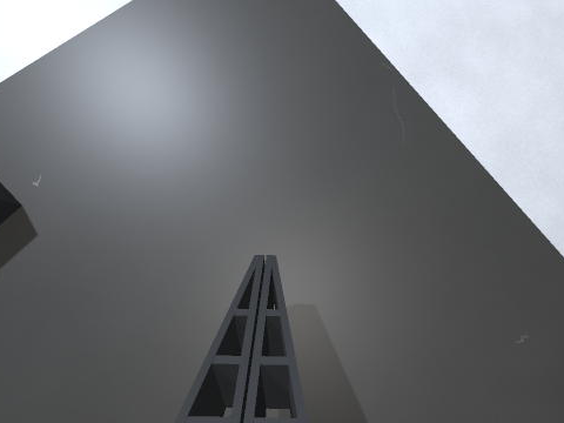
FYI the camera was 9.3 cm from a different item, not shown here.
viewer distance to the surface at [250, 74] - 13.3 cm
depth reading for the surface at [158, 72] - 13.3 cm
